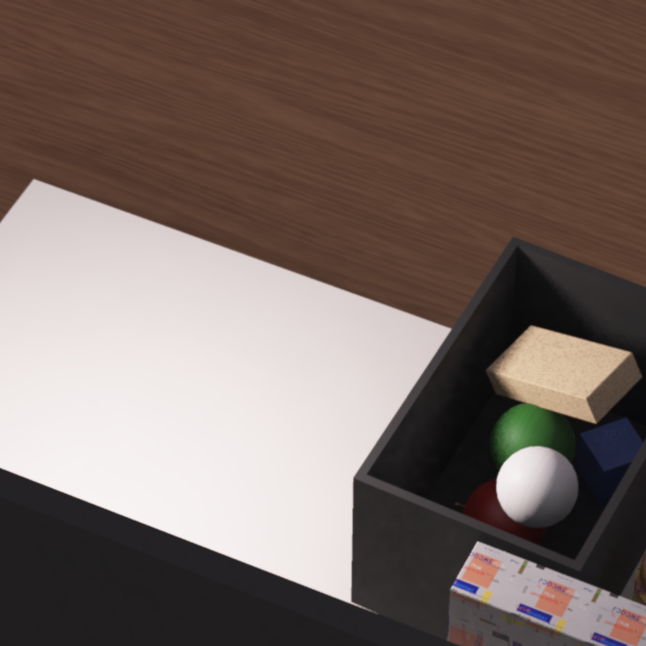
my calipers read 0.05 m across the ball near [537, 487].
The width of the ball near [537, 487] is 0.05 m.
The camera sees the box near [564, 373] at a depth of 1.79 m.
